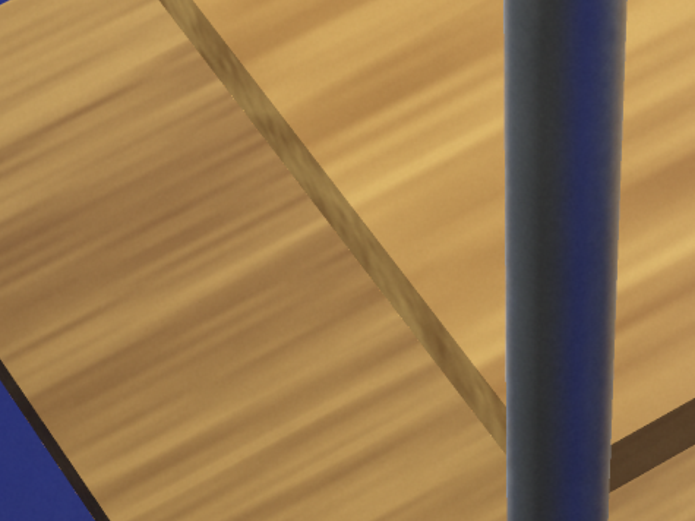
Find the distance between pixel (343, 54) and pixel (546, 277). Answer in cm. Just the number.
8.6
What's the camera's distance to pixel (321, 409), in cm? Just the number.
67.6
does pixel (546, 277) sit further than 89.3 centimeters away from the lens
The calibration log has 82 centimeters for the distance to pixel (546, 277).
No
